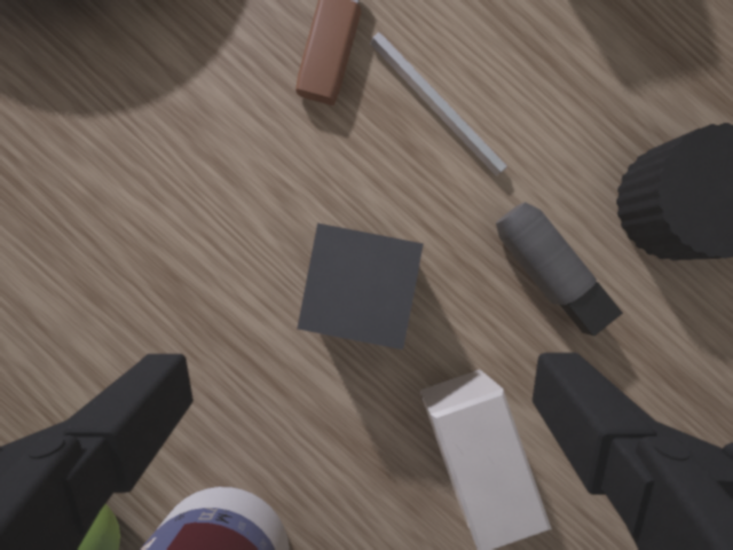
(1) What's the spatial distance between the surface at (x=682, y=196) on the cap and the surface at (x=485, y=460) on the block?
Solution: 5 inches
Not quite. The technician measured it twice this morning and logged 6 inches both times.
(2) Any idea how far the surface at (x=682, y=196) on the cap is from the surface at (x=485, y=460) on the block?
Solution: 6 inches
